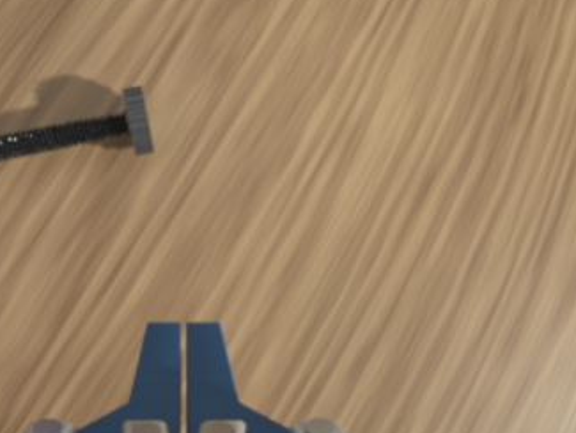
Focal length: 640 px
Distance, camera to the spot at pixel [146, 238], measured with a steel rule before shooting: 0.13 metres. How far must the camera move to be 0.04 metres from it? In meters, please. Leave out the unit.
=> 0.09
